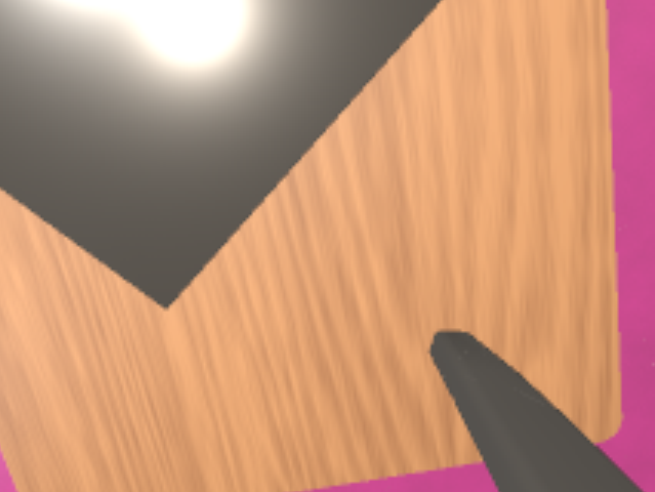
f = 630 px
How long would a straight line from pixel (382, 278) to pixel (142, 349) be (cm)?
15.5 cm
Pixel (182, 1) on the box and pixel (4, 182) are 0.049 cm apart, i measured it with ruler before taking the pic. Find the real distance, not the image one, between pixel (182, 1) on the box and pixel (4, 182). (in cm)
0.049 cm can't be right. It looks like about 13.4 cm.
